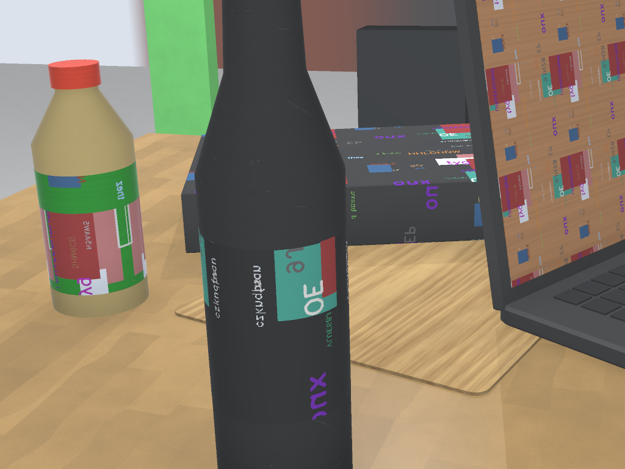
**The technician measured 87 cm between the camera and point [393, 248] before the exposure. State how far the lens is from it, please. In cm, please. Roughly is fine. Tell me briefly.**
The z-distance from the camera to point [393, 248] is 87 cm.

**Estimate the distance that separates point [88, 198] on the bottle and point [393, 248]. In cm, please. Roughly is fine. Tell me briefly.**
Measured point to point, point [88, 198] on the bottle and point [393, 248] are 29 cm apart.

